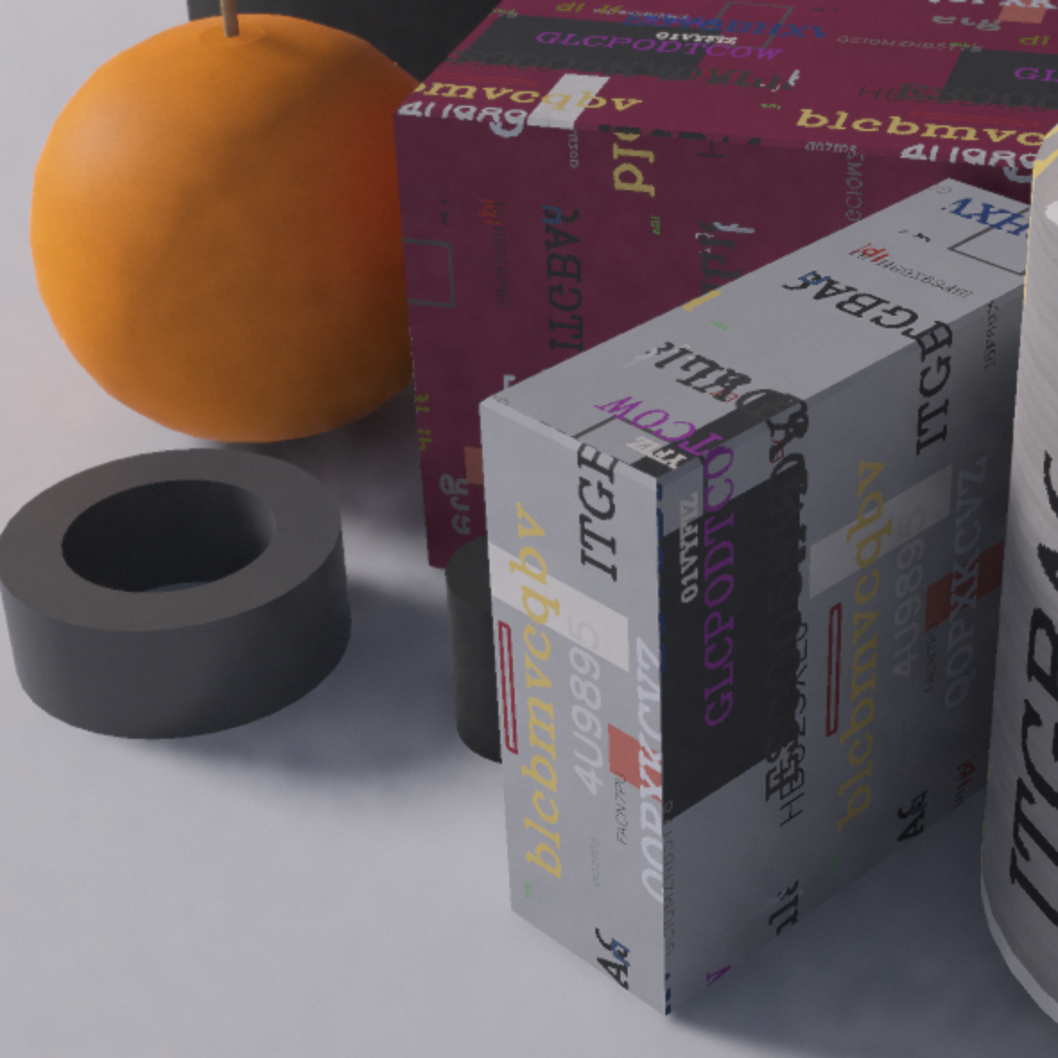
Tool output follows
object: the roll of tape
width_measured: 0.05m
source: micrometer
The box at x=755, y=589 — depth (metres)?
The box at x=755, y=589 is at a depth of 0.27m.
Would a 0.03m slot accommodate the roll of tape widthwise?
no
